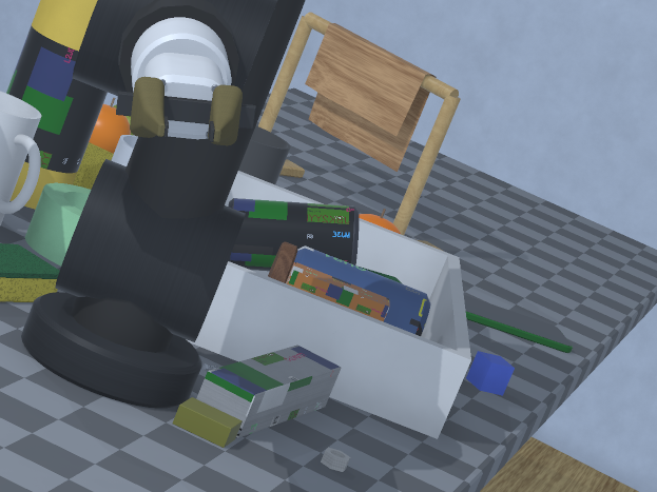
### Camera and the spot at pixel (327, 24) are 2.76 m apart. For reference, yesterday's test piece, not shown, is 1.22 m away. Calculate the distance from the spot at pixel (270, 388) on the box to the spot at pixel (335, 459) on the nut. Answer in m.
It comes to 0.07 m.

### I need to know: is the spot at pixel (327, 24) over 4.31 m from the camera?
No.

